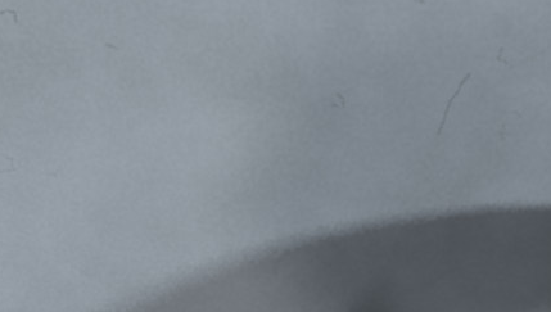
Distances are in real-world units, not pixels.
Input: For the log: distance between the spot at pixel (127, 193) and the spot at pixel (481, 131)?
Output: Roughly 2.8in in a straight line.
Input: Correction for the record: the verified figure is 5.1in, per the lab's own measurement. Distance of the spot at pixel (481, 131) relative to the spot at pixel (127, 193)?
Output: I'll go with the given 5.1in.
